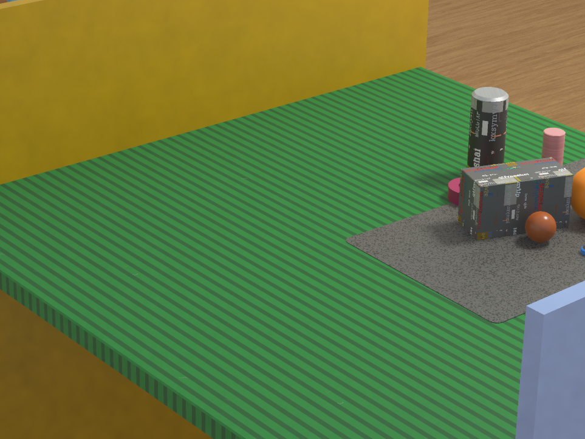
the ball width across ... 0.04 m
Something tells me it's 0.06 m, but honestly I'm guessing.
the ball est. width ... 0.04 m
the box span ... 0.15 m
